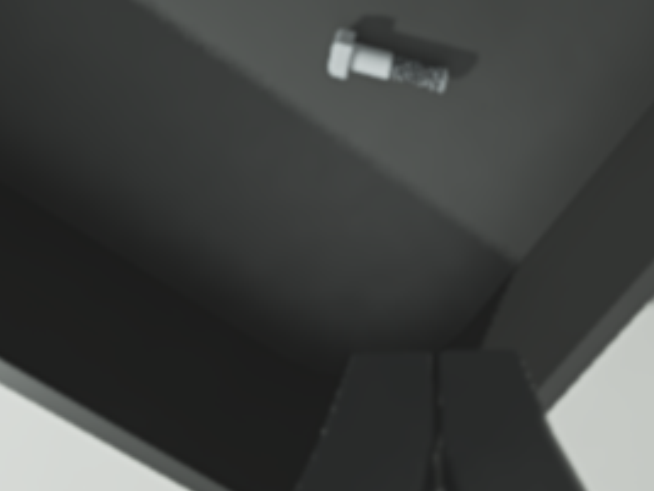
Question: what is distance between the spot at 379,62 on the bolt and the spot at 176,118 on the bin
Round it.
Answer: approximately 5 centimetres

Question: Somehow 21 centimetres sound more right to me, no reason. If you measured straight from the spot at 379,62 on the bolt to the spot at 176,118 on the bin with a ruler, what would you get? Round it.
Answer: approximately 5 centimetres

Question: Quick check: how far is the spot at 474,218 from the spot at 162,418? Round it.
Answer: approximately 9 centimetres

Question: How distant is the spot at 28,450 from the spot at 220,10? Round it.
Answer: approximately 14 centimetres

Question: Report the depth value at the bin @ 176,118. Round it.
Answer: approximately 21 centimetres

